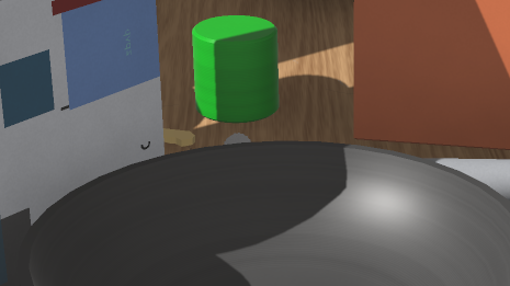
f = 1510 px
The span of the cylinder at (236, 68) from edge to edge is 1.2 in.
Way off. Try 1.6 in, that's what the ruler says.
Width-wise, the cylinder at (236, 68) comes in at 1.6 in.
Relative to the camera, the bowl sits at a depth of 23.5 in.
